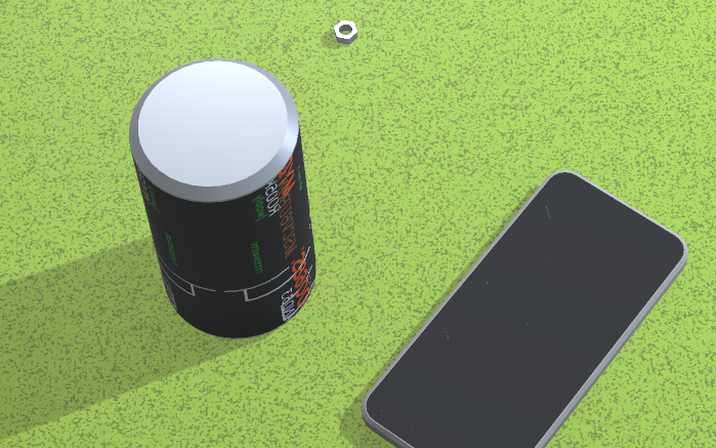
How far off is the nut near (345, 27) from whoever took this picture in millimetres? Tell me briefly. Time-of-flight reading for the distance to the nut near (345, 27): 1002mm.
Depth: 1002mm.

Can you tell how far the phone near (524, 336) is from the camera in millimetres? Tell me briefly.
The camera is 910mm from the phone near (524, 336).

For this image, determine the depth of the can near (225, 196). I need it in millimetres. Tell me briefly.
822mm.

